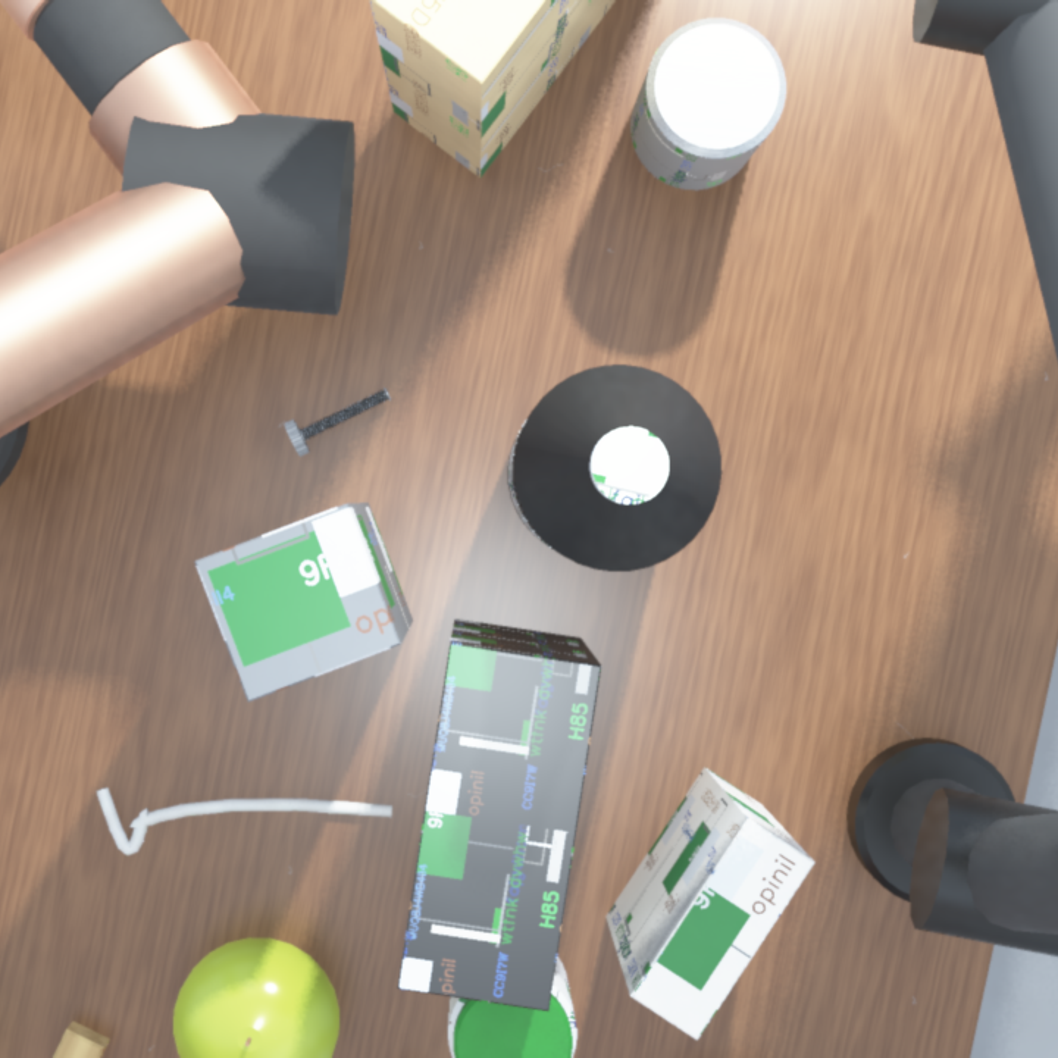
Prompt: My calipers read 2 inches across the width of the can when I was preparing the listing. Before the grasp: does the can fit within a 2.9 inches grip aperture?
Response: yes

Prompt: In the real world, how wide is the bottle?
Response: 2.7 inches

